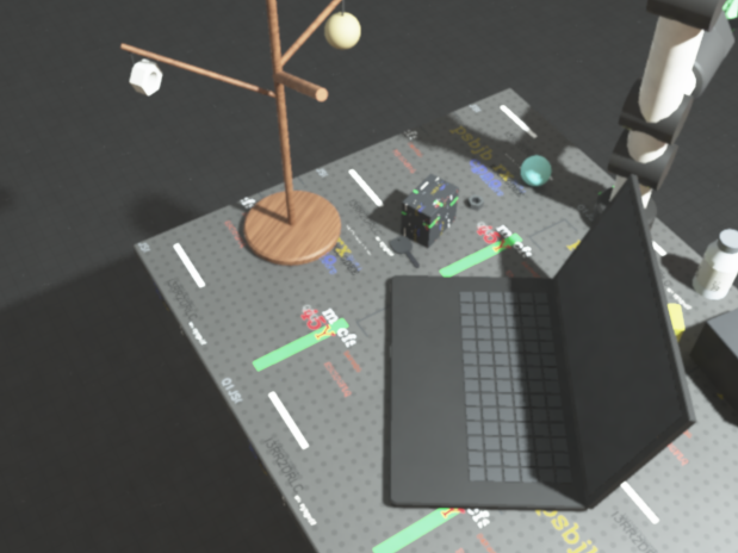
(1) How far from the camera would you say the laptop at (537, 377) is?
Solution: Close to 104 centimetres.
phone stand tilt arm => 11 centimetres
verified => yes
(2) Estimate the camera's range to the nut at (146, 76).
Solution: It's about 98.7 centimetres away.
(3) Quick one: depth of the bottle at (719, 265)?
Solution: 108.5 centimetres, roughly.
